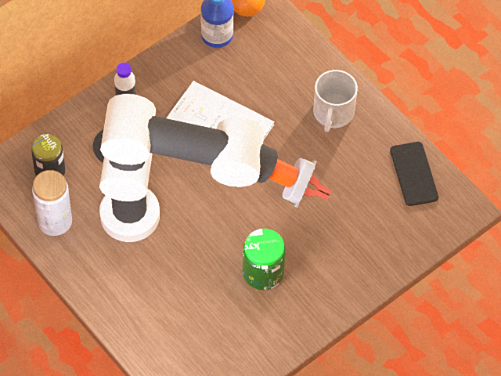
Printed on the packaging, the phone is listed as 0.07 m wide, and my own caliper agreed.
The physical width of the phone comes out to 0.07 m.
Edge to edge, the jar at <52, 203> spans 0.07 m.
